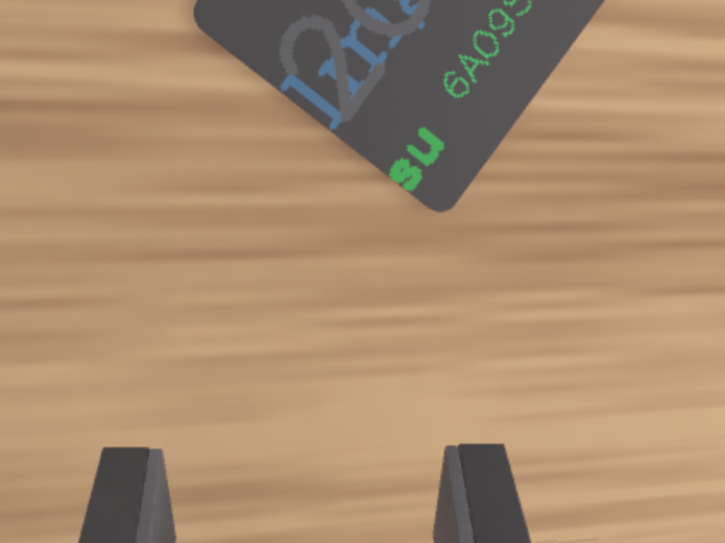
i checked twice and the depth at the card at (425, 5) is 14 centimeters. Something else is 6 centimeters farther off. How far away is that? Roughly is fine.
20 centimeters
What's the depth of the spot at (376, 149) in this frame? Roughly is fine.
14 centimeters
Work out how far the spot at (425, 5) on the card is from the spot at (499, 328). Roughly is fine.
5 centimeters
